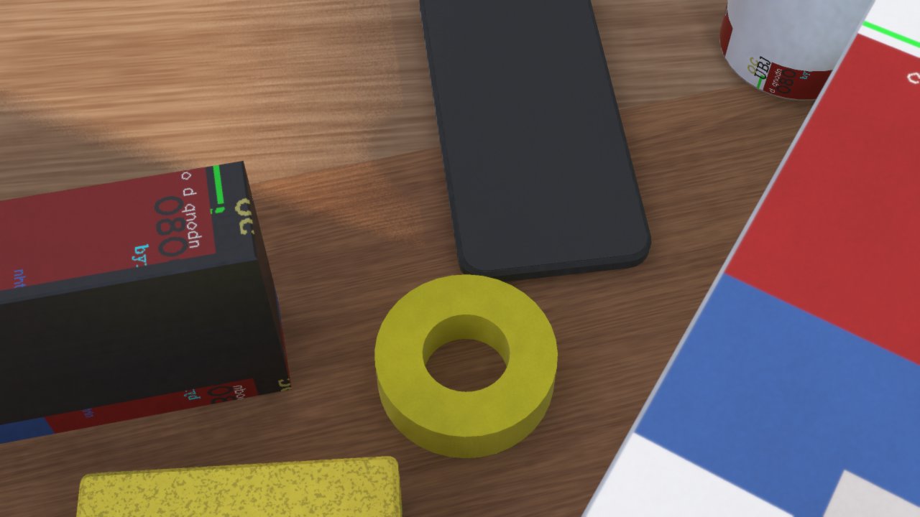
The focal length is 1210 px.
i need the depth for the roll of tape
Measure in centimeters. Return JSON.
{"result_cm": 43.1}
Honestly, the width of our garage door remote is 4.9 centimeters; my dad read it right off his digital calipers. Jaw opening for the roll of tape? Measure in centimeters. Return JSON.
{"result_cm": 6.6}
